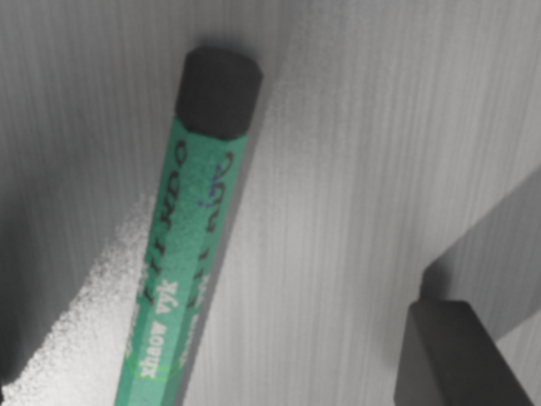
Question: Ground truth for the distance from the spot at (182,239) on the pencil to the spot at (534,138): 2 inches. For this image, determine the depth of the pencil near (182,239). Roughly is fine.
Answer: 3 inches

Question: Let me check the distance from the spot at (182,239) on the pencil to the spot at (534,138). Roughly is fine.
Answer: 2 inches

